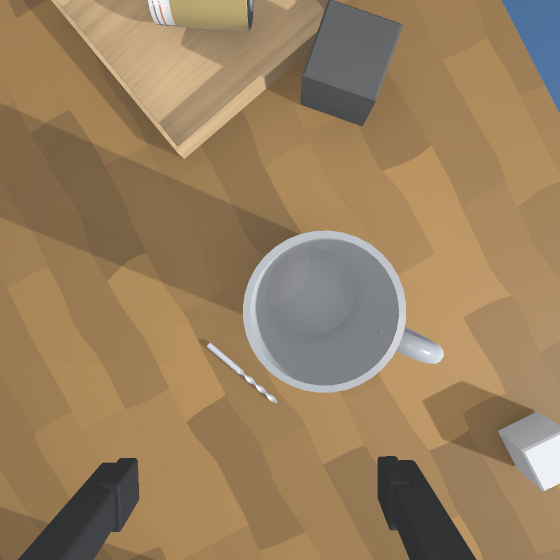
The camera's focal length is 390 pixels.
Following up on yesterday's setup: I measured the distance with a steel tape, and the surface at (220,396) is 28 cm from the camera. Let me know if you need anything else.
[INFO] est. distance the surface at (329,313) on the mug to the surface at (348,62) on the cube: 15 cm
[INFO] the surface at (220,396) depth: 28 cm
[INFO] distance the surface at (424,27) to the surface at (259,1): 11 cm
